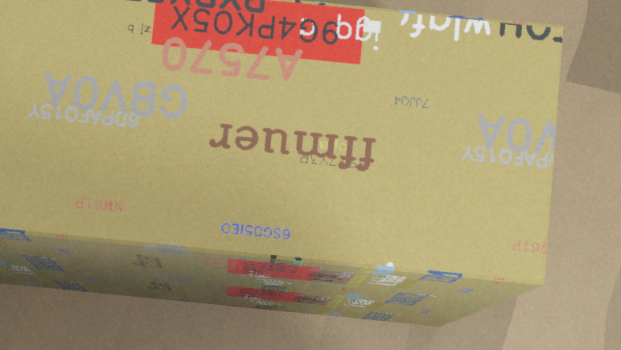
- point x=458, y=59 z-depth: 443 mm.
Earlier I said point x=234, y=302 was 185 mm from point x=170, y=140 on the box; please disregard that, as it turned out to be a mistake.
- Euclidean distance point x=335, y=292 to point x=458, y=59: 106 mm.
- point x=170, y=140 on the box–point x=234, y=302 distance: 192 mm.
